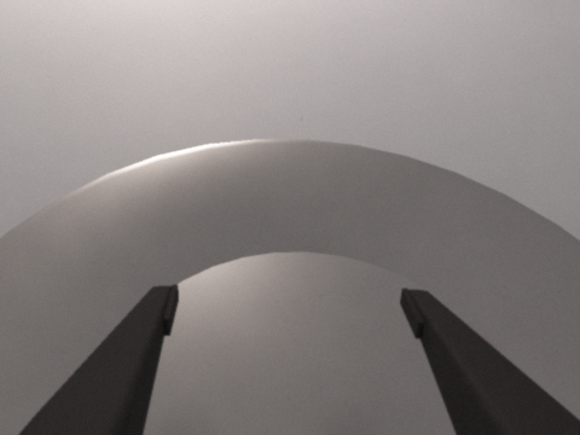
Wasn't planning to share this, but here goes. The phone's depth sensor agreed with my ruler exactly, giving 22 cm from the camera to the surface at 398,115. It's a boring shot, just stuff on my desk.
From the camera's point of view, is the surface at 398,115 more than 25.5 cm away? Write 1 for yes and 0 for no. 0
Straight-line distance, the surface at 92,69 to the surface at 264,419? 17 cm.
